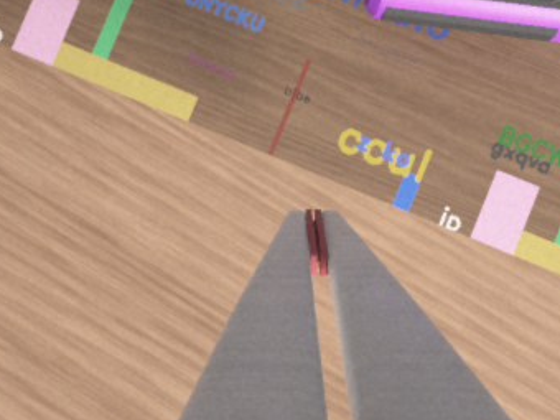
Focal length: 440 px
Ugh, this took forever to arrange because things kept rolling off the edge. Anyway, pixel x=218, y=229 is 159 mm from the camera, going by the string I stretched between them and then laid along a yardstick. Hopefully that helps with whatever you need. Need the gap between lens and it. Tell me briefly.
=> 159 mm from the camera.
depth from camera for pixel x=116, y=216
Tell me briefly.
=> The depth is 158 mm.
